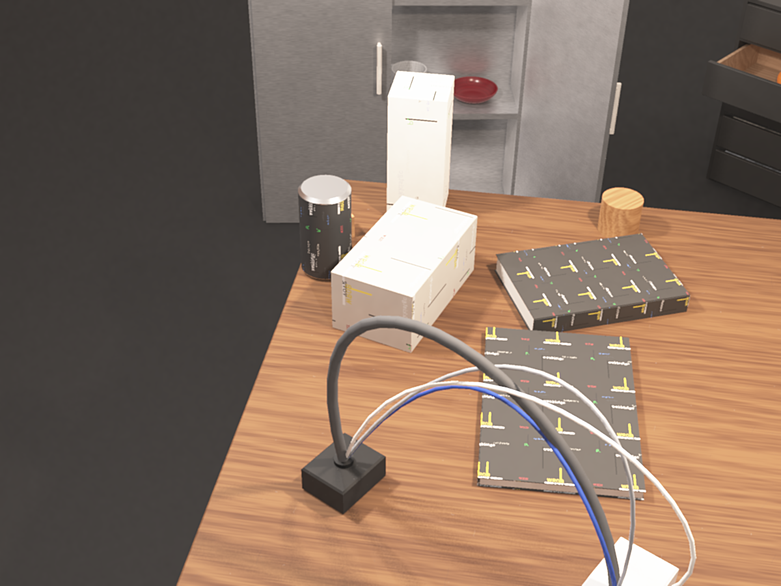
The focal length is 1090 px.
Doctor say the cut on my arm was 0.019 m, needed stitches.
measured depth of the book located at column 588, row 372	1.2 m
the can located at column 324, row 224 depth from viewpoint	1.3 m
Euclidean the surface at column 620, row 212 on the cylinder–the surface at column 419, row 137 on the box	0.3 m
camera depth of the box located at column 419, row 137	1.4 m
